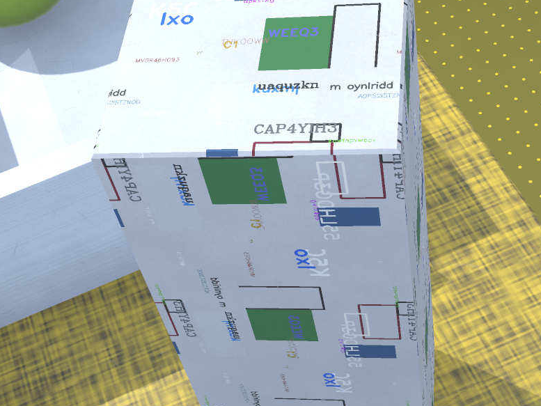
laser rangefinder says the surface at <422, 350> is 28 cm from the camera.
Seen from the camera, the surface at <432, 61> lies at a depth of 121 cm.
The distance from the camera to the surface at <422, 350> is 28 cm.
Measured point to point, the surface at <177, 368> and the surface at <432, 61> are 88 cm apart.
